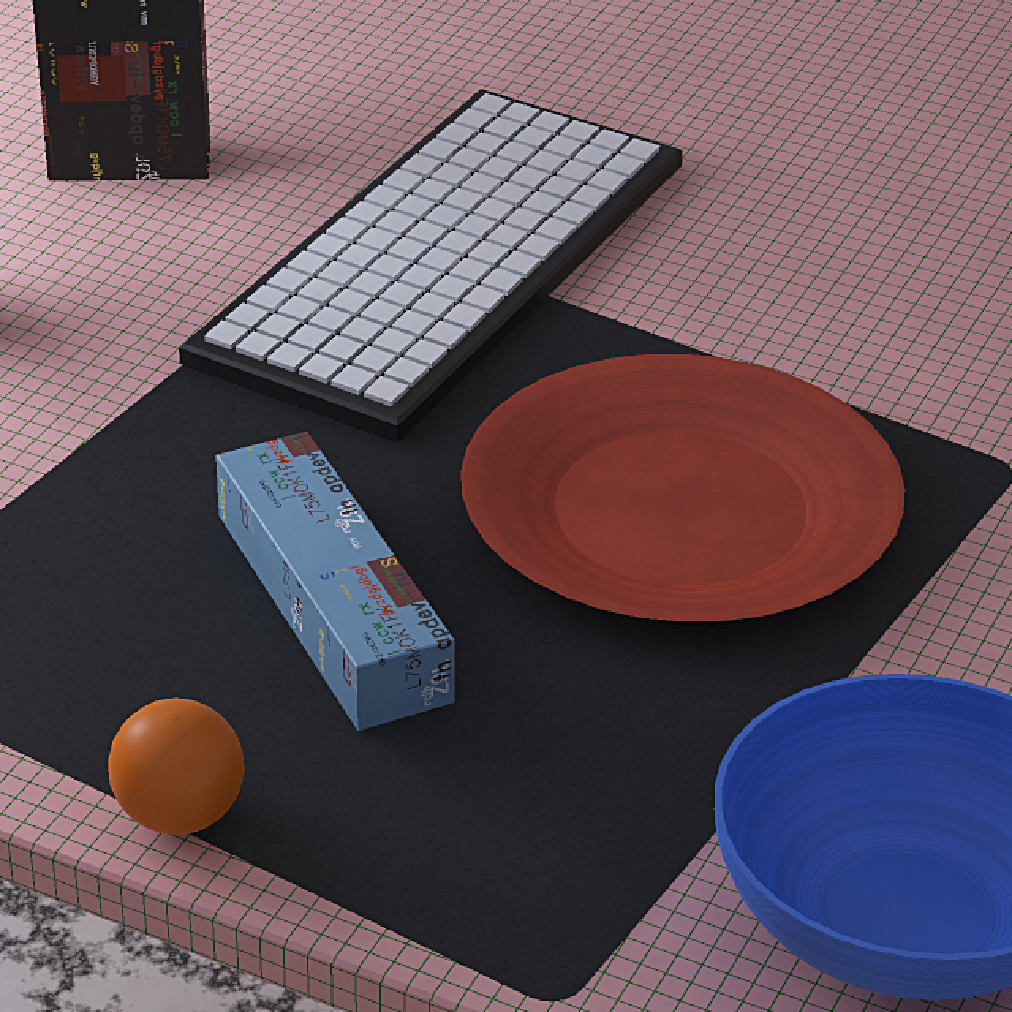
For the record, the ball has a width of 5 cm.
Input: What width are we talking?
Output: 5 cm
